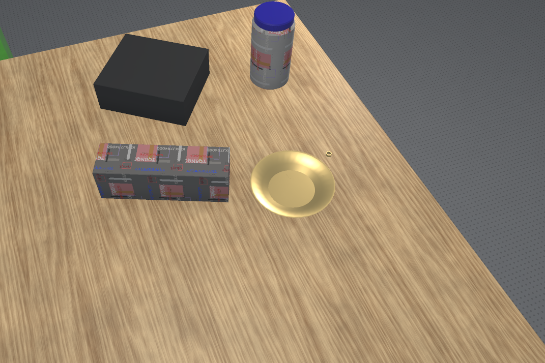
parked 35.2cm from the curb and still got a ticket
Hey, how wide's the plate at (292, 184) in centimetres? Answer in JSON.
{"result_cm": 14.2}

